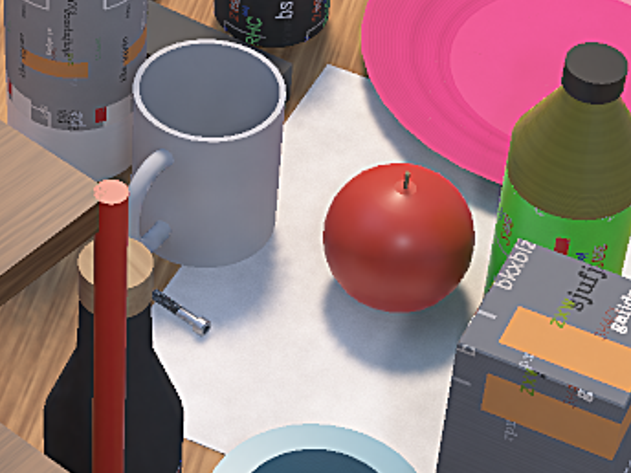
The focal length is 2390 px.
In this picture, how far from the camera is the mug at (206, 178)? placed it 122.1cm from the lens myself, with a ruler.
122.1cm
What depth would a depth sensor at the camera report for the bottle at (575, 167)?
114.5cm
